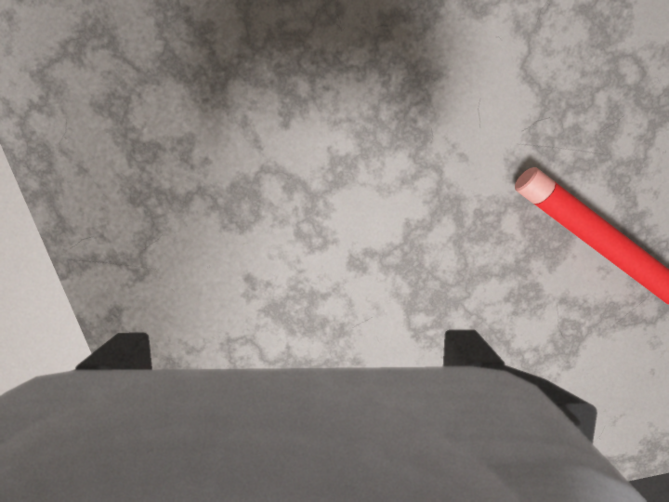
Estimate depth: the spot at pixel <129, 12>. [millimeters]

approximately 209 millimetres

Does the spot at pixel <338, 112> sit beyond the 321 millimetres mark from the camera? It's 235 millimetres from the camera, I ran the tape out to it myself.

no

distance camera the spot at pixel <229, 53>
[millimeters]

approximately 228 millimetres

